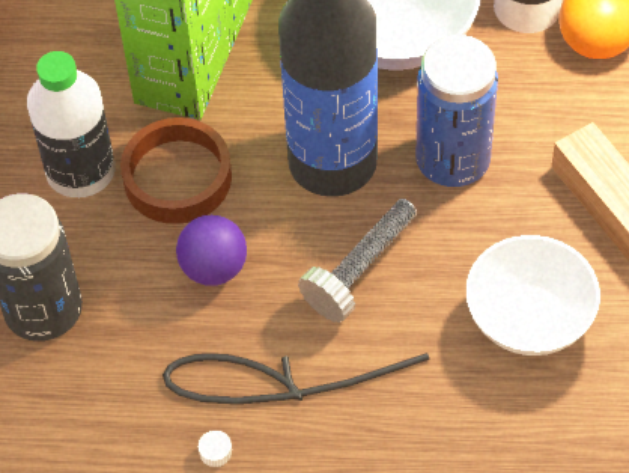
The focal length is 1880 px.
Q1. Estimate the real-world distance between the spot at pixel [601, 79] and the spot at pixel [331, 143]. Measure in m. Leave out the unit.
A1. 0.27

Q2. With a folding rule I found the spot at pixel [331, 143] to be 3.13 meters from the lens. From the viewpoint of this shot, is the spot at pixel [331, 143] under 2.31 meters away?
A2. No.

